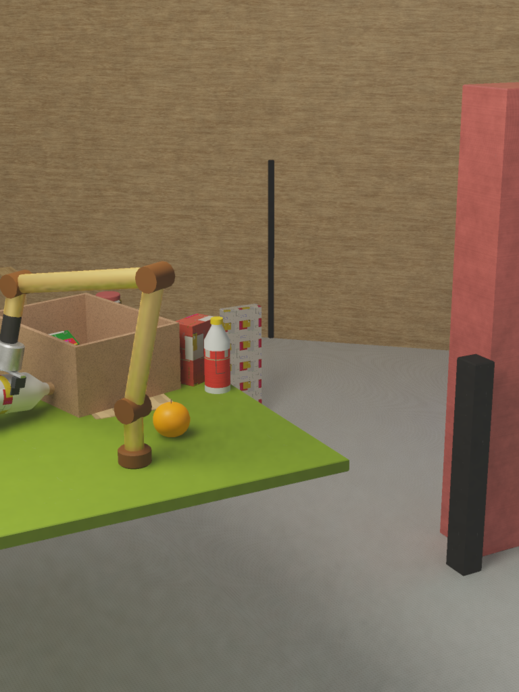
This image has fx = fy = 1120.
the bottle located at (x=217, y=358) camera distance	2.71 m.
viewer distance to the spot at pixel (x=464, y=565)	3.59 m.
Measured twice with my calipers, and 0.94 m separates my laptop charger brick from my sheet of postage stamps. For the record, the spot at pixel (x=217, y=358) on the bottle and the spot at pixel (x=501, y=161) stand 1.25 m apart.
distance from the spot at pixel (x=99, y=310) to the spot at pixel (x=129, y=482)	0.86 m.
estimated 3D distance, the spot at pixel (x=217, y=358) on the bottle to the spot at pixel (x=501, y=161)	1.25 m.
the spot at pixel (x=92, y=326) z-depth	3.15 m.
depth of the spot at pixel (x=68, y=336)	3.04 m.
